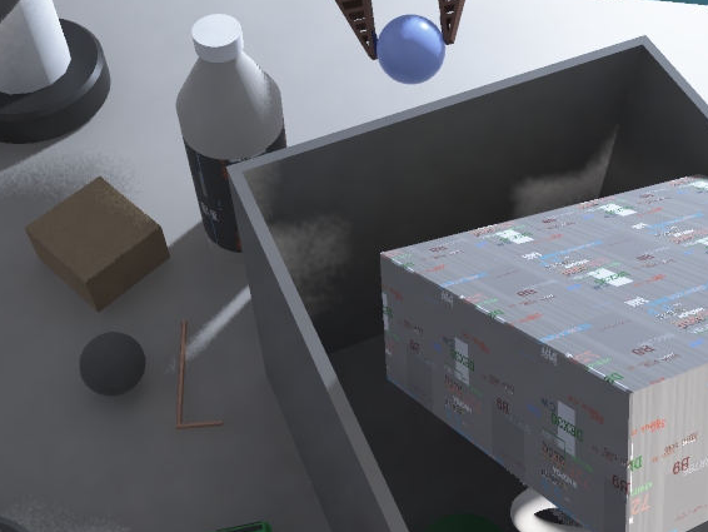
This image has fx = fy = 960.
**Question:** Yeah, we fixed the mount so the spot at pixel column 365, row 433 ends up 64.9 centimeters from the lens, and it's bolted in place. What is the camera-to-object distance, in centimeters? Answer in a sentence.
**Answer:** That's 64.9 cm.

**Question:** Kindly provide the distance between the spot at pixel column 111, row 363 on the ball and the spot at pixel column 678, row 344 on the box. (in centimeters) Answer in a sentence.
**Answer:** I get 41.8 cm.

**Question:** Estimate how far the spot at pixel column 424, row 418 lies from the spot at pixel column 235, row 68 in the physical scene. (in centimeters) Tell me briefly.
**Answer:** Straight line: 26.3 cm.

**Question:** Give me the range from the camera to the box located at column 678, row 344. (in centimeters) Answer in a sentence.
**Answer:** That's 32.5 cm.

